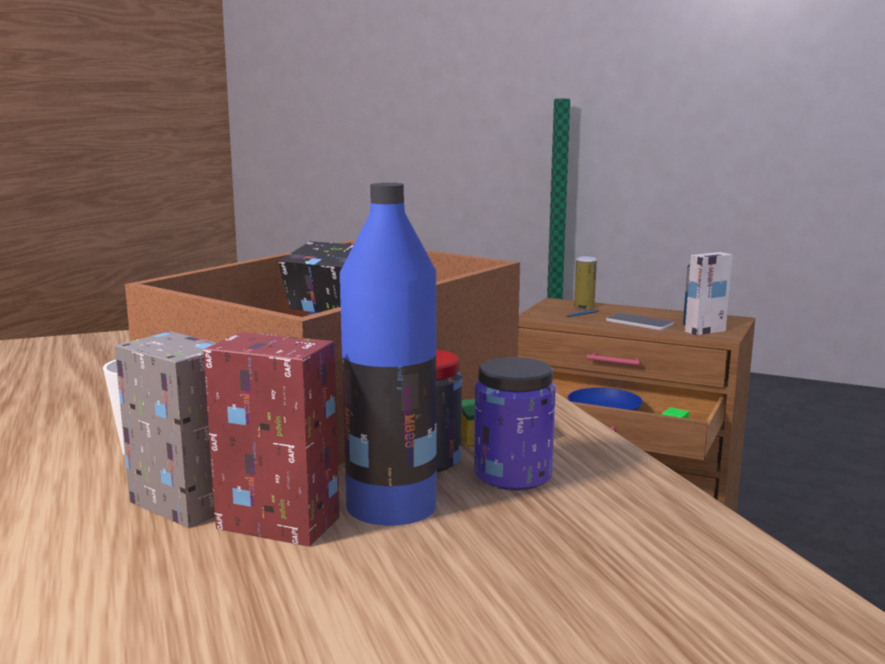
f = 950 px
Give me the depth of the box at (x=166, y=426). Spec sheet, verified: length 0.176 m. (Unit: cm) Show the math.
True size ≈ 17.6 cm (your figure)
Edge pixels: (164, 516), (165, 333)
Size in pixels = sqrt((165 - 164)^2 + (516 - 333)^2) = 183 px
Distance from the camera = focal length * true size / size in pixels = 950 * 17.6 / 183 = 91.4 cm
